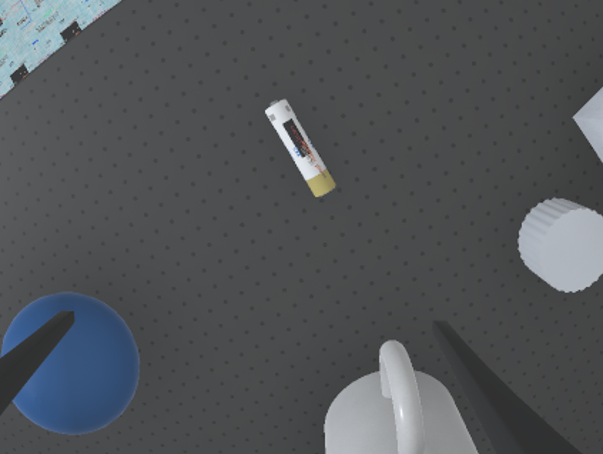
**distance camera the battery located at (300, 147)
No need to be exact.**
0.21 meters.

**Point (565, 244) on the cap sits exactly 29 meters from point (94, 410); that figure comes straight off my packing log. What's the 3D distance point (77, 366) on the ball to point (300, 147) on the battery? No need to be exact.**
0.13 meters.

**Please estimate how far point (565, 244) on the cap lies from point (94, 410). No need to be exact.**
About 0.22 meters, going by the photo. Is 29 meters a typo?

